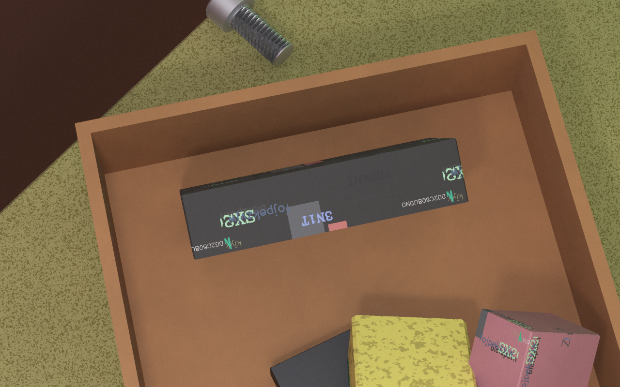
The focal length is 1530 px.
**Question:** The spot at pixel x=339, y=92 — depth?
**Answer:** ~0.983 metres

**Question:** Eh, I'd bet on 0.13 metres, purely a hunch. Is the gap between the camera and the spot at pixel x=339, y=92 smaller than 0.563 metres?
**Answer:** No

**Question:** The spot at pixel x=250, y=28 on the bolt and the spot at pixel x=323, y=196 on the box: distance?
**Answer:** ~0.172 metres

